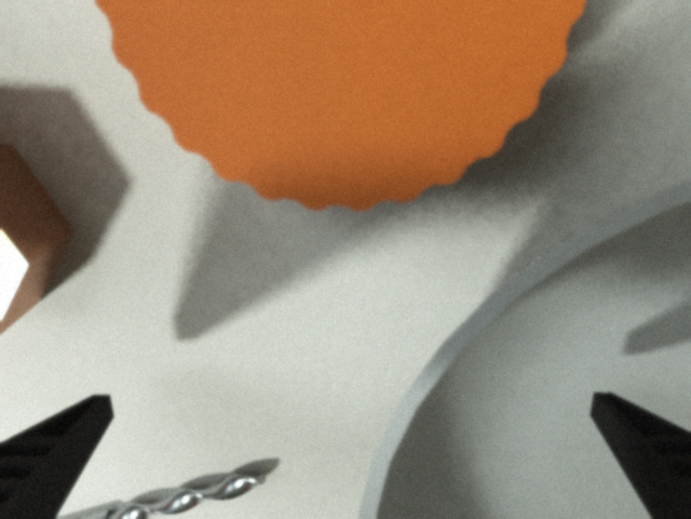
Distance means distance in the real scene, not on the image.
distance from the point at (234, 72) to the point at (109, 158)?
roughly 0.04m
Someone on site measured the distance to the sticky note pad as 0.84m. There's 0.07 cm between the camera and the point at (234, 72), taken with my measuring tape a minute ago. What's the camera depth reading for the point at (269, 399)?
roughly 0.12m
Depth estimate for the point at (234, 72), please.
It looks closer to 0.07m, so I'd double-check that 0.07 cm.
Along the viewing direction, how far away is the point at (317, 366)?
roughly 0.11m
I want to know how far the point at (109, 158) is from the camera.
roughly 0.1m
